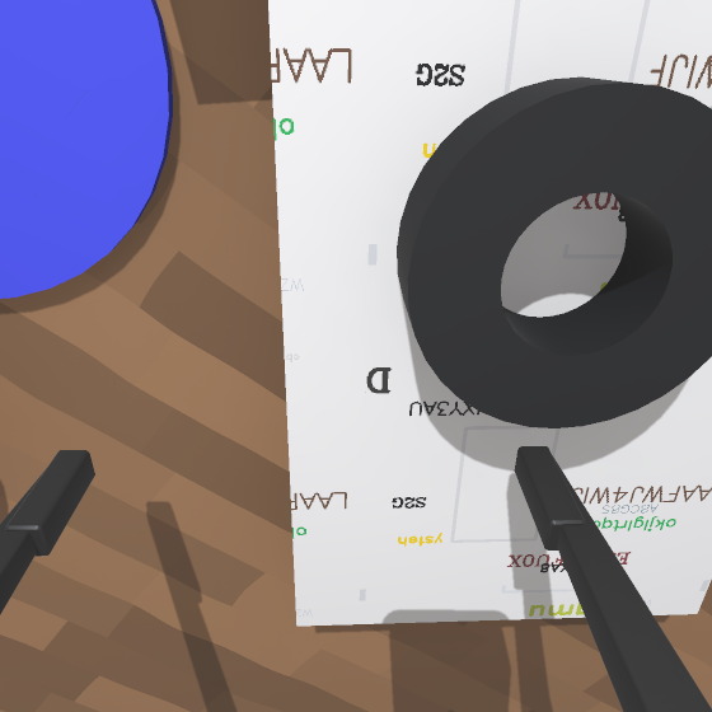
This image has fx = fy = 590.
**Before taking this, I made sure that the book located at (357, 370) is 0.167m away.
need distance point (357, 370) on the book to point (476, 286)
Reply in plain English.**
Taking depth into account, point (357, 370) on the book and point (476, 286) are 0.048m apart.

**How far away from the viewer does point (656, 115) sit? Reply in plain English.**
Point (656, 115) is at a depth of 0.117m.

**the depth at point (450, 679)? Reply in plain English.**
The distance from the camera to point (450, 679) is 0.27m.

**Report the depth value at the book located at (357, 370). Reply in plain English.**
The camera sees the book located at (357, 370) at a depth of 0.167m.

